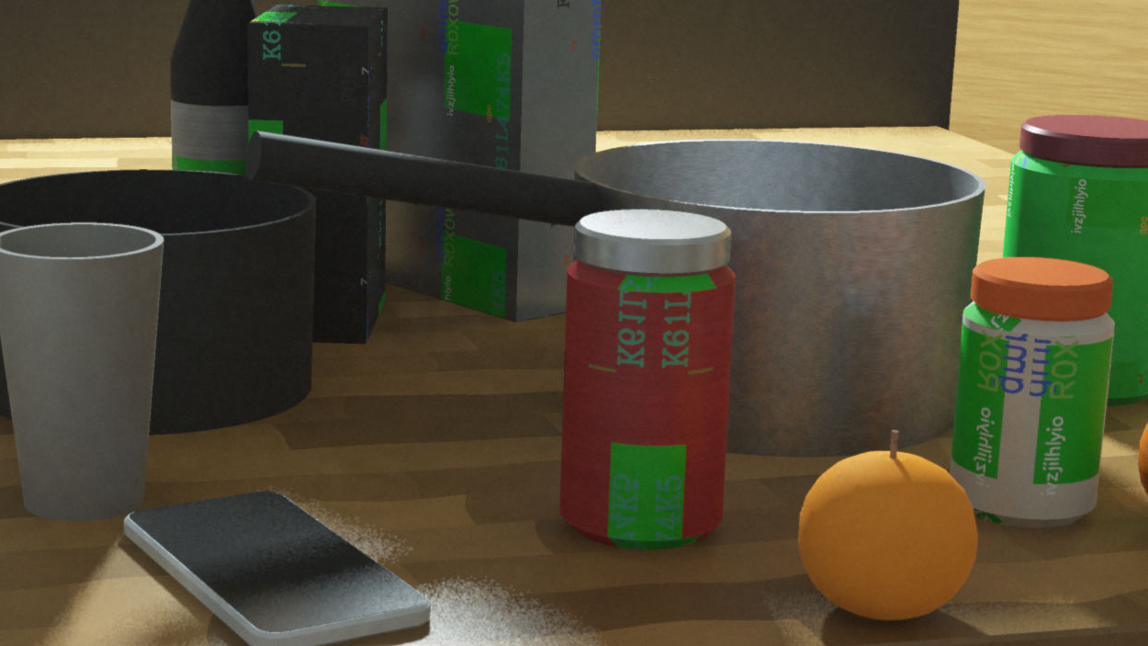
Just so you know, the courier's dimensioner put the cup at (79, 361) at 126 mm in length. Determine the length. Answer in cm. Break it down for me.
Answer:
True size = 12.6 cm, as given
So the length is 12.6 cm.
